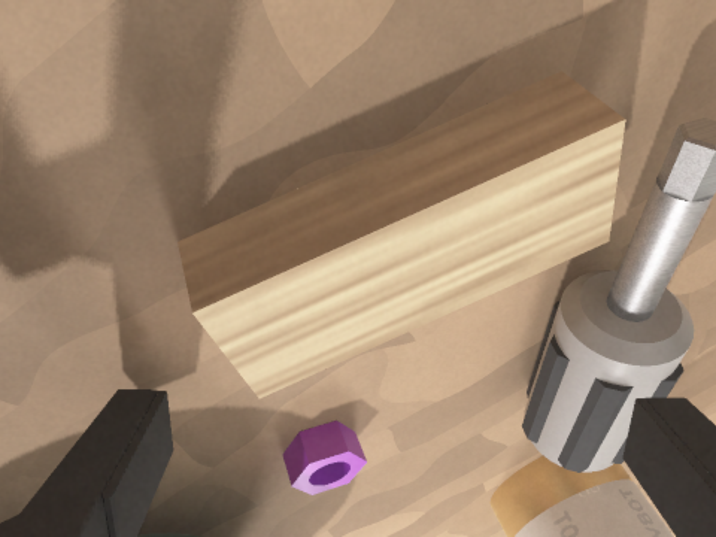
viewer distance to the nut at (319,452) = 5.1 inches
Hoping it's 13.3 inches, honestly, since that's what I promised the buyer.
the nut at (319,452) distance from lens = 5.1 inches
